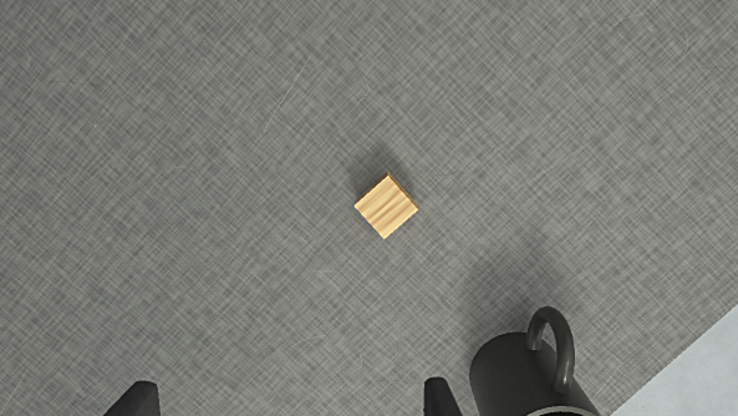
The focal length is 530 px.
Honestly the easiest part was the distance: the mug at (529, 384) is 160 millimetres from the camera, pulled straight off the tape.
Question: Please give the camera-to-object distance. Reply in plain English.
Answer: The mug at (529, 384) sits 160 millimetres from the camera.

